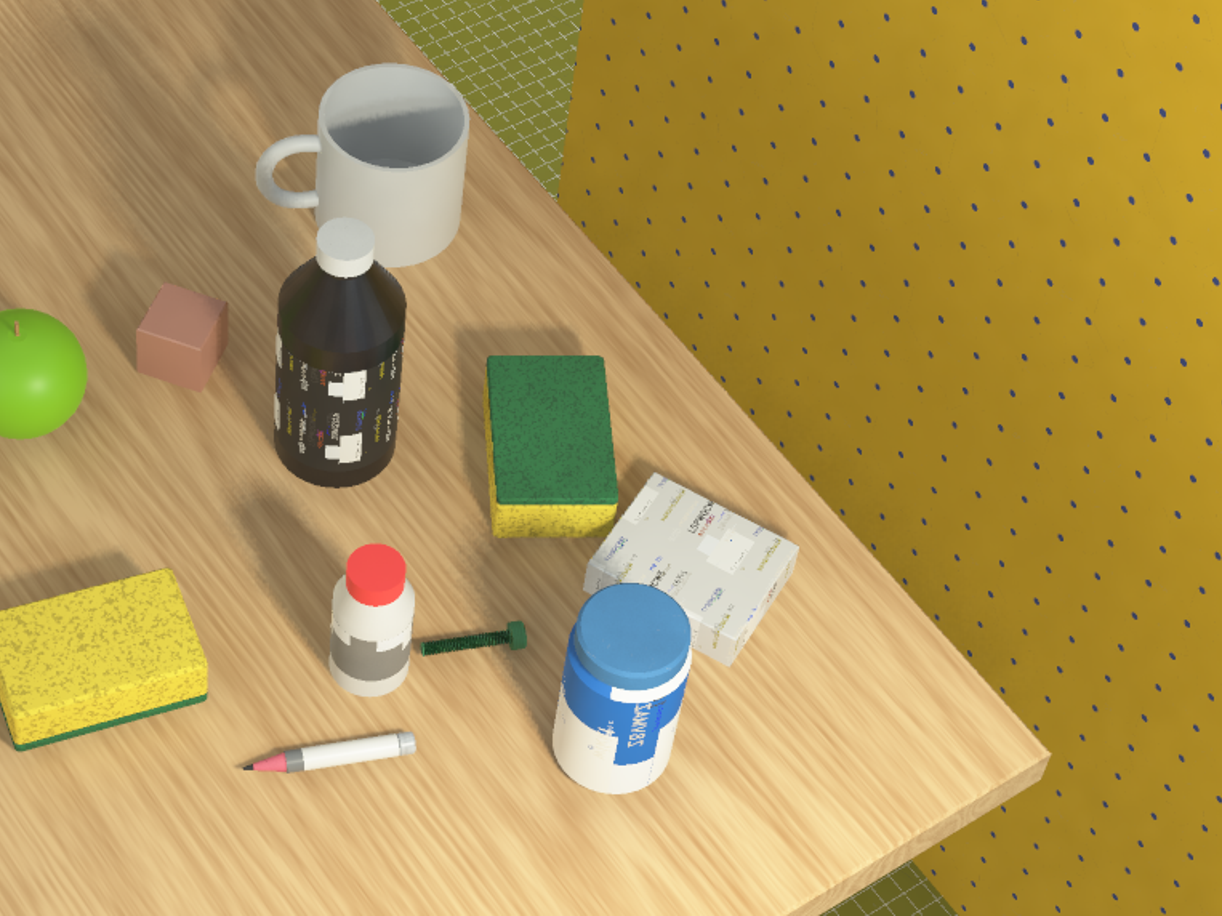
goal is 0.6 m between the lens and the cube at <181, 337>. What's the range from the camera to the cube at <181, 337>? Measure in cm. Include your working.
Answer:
Physical size ≈ 5.1 cm
Opposite edges: (140, 323), (224, 350)
Apparent size = √((224 − 140)² + (350 − 323)²) = 88 px
Focal length ≈ 2950 px
Distance = focal length × physical size / apparent size = 2950 × 5.1 / 88 = 171.0 cm
